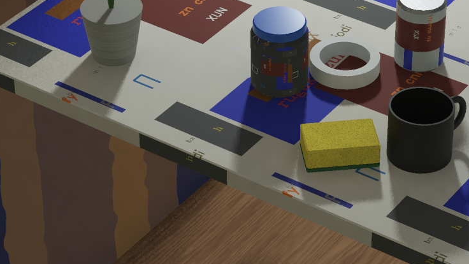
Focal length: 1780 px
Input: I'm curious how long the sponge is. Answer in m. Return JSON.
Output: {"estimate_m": 0.11}
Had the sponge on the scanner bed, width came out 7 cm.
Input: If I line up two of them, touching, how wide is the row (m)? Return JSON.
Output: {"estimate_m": 0.14}
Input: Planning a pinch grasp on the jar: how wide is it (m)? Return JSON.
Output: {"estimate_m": 0.08}
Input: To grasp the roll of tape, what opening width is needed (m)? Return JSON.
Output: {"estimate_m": 0.1}
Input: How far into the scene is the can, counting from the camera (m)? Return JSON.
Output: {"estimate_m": 2.6}
